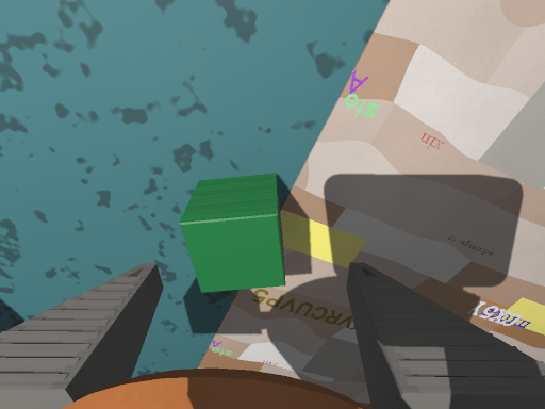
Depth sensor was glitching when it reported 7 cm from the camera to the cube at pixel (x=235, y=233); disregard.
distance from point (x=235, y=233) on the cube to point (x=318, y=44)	6.8 cm
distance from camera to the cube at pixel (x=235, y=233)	9.4 cm
